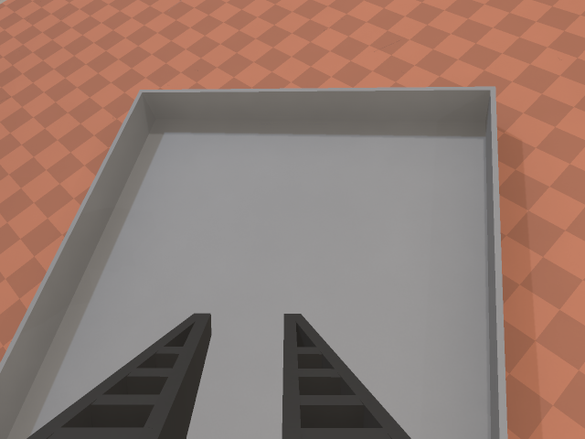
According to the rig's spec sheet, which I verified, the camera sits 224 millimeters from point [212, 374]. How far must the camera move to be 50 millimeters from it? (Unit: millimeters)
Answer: 174 millimeters
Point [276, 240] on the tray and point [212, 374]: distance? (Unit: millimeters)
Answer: around 71 millimeters
